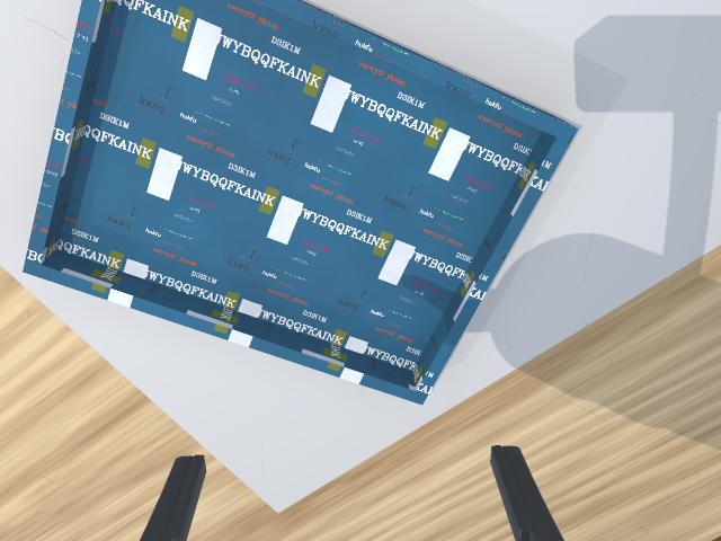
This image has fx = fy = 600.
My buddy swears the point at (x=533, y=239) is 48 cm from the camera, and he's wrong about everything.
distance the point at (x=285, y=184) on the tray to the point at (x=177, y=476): 18.9 cm.
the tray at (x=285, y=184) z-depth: 30.1 cm.
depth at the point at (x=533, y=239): 32.2 cm.
